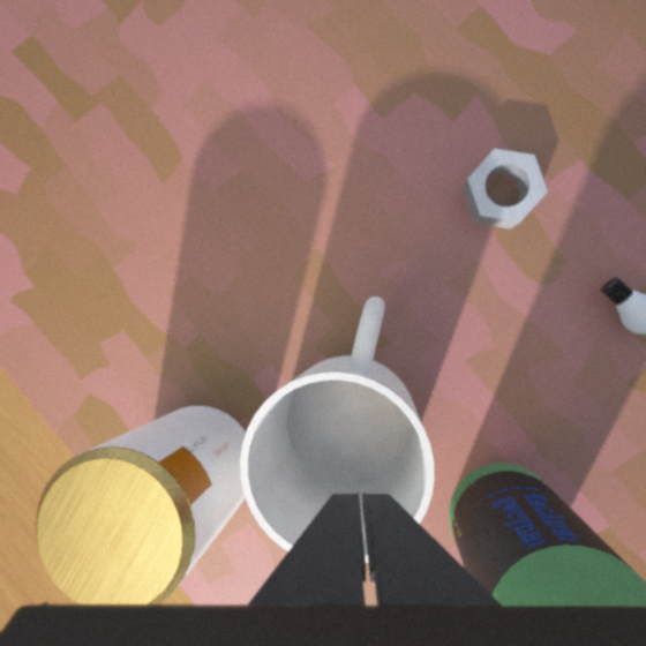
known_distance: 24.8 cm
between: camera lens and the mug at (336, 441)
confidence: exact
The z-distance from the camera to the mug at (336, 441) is 24.8 cm.
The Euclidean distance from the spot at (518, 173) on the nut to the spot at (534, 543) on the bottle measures 16.3 cm.
